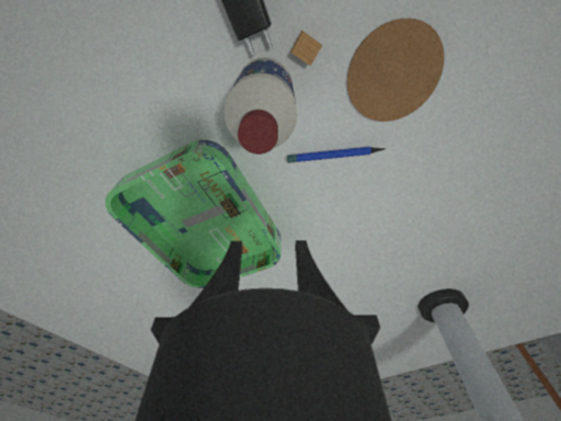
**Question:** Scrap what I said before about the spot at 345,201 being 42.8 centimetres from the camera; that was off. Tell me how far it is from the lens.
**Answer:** It's roughly 40.5 centimetres from the lens.

